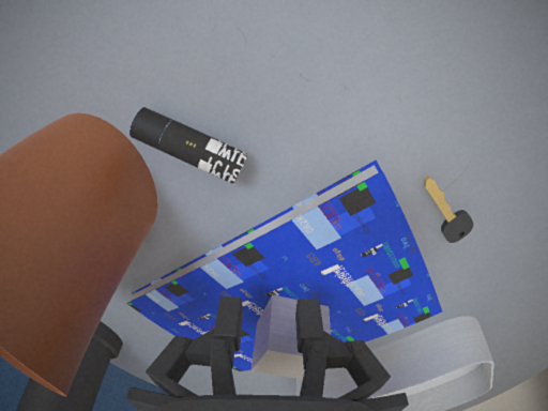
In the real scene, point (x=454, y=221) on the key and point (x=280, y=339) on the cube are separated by 0.113 m, point to point.
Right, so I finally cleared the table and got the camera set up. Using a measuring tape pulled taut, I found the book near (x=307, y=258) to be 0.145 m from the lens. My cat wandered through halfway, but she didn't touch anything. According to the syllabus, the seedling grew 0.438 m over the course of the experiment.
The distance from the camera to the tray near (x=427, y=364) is 0.184 m.
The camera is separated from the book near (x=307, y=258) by 0.145 m.
